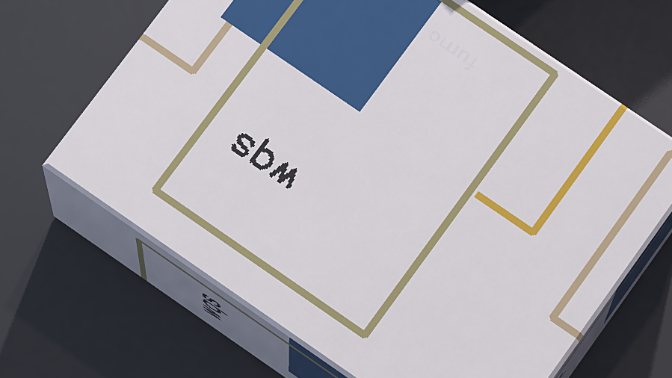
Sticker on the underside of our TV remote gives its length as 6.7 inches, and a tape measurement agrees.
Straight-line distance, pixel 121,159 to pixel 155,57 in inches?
0.8
